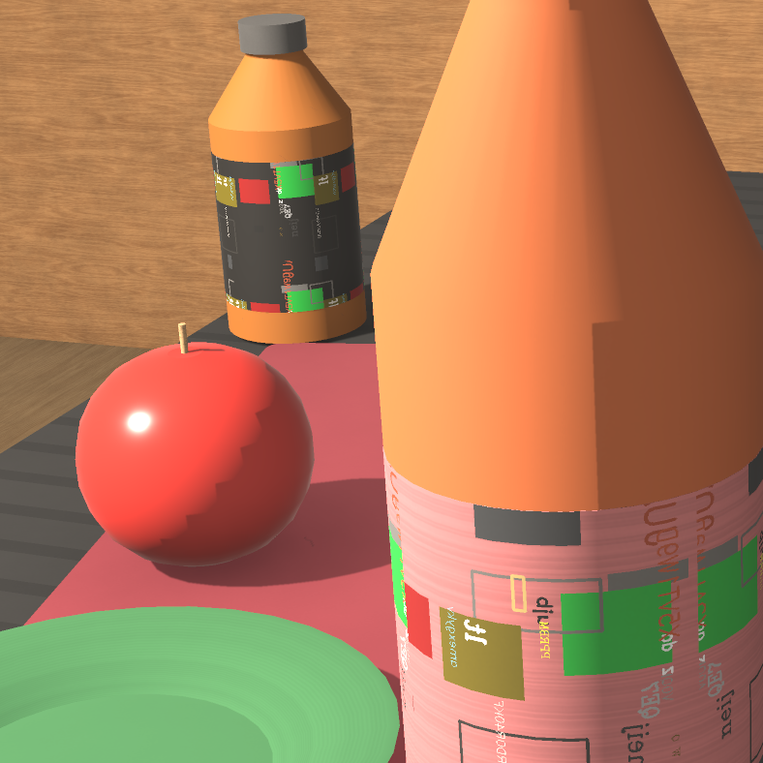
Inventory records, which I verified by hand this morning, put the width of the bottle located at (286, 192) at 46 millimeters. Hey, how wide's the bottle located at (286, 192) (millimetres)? 46 millimeters.
